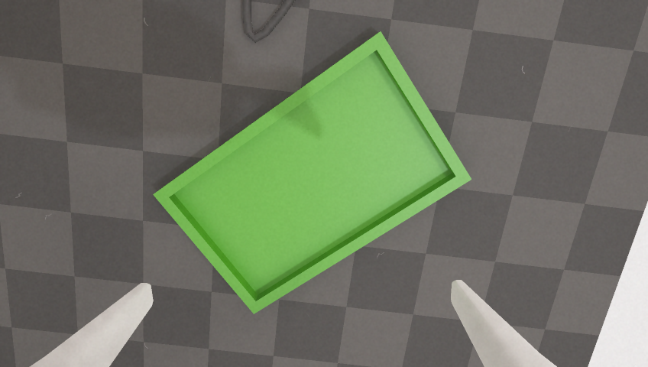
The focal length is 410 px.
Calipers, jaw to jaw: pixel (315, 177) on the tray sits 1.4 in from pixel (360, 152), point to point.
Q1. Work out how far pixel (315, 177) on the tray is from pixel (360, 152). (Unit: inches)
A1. 1.4 in.

